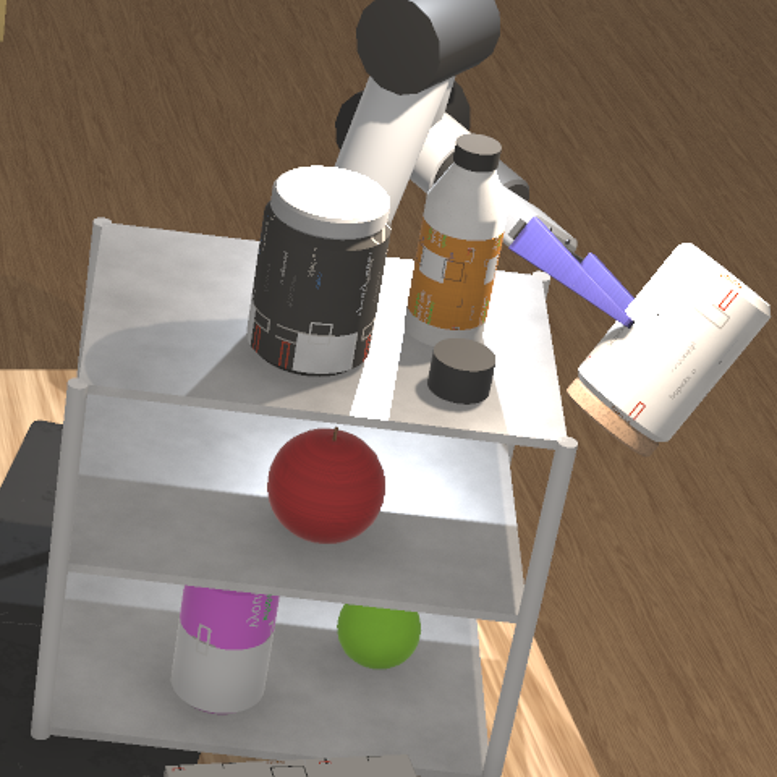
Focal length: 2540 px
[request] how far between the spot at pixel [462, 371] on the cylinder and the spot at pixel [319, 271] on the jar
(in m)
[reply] 0.12 m
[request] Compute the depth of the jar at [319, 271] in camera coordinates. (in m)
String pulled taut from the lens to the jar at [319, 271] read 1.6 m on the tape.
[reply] 1.6 m
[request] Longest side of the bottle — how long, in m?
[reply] 0.14 m
